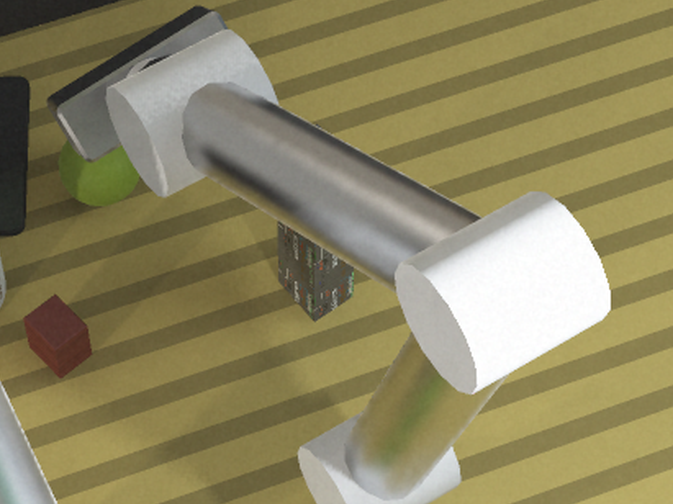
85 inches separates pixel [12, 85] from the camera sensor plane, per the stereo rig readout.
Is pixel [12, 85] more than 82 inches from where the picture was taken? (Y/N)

Y

